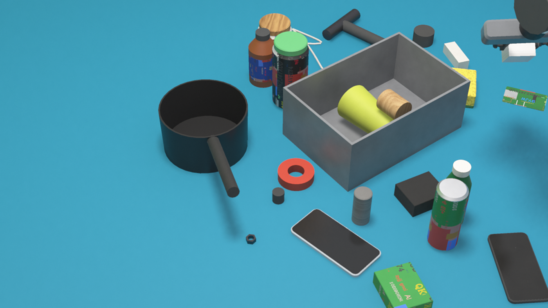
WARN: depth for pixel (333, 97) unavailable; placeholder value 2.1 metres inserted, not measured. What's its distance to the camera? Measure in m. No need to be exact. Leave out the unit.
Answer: 1.7
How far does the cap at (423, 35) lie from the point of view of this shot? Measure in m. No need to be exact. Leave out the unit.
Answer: 1.9
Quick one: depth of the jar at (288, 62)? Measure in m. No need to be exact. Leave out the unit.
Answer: 1.7
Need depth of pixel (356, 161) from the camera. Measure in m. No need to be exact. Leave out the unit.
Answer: 1.5
